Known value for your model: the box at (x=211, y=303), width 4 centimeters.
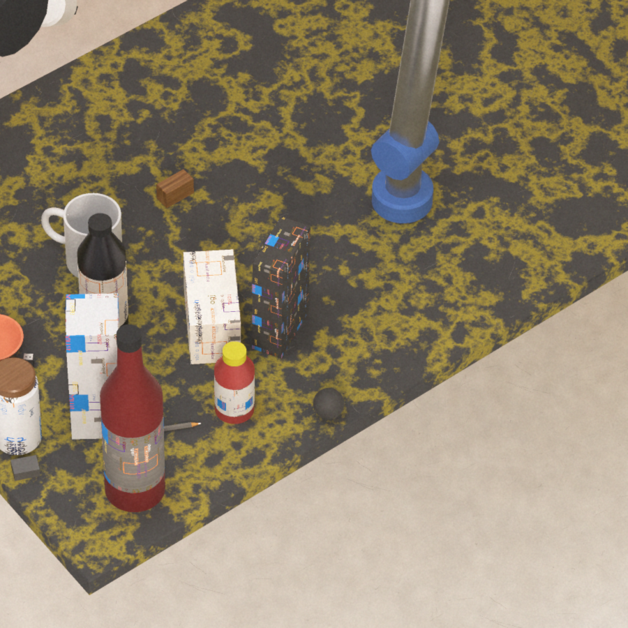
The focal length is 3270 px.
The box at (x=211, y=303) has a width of 4 centimeters.
